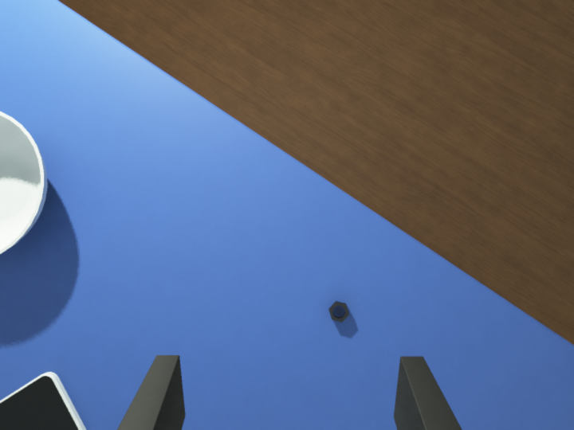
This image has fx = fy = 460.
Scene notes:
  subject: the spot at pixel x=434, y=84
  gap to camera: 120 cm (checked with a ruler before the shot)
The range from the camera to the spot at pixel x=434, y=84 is 120 cm.
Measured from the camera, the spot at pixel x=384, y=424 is 37.4 cm away.
